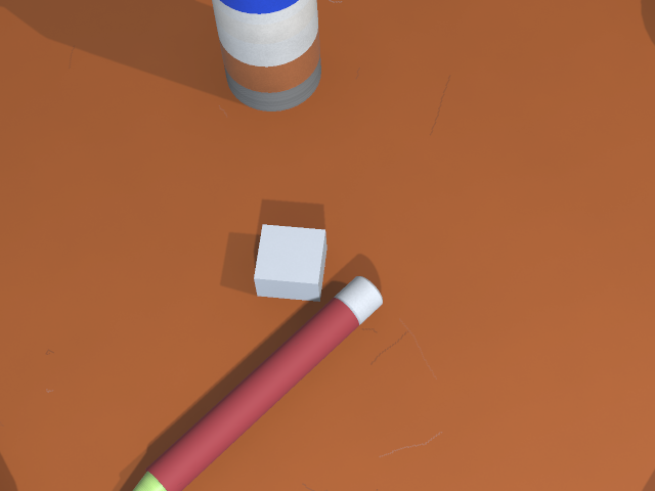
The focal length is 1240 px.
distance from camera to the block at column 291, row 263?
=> Measured from the camera, the block at column 291, row 263 is 51.6 centimetres away.
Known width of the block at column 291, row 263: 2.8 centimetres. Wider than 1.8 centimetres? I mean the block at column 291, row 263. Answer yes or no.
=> yes
